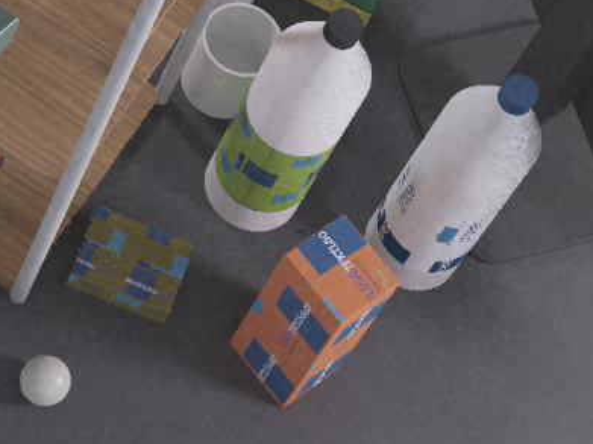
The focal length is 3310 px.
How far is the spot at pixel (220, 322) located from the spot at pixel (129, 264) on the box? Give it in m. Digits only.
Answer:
0.1
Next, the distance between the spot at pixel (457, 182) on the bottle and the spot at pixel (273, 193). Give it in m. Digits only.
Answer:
0.18
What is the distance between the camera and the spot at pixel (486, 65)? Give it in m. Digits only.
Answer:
3.04
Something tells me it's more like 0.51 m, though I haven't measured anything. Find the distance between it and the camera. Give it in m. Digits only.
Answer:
3.04
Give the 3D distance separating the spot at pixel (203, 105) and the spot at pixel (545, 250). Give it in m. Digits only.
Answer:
0.33
